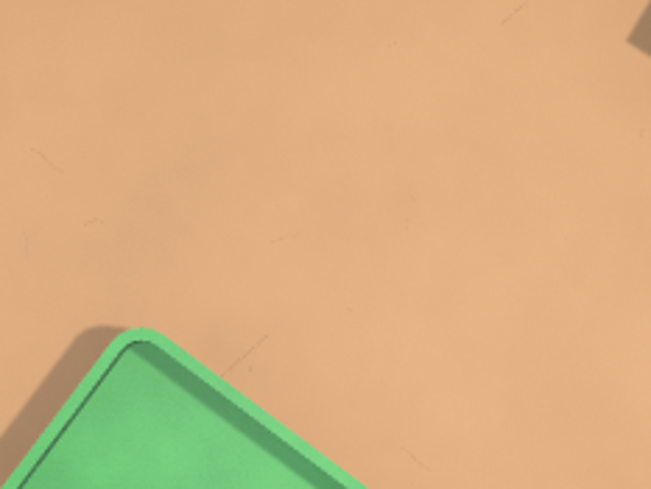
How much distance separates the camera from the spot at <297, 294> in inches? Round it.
12 inches
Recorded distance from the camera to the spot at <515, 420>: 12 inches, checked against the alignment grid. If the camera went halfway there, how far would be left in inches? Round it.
6 inches
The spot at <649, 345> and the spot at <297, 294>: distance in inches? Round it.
5 inches
